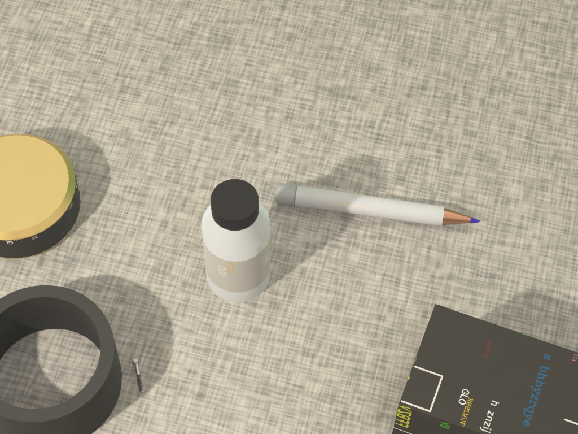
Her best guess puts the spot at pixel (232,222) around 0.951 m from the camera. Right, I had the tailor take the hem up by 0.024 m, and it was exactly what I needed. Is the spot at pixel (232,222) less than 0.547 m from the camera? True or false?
False.
